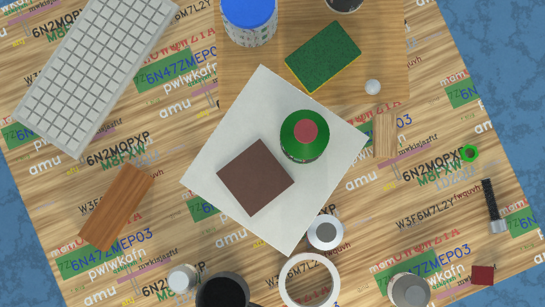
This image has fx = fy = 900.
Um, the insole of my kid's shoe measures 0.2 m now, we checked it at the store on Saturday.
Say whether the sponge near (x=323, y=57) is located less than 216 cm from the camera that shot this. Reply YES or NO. YES
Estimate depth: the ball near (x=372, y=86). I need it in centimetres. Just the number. 144
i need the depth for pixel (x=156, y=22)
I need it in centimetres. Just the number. 146
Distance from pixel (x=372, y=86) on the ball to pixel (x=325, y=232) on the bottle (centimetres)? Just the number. 26
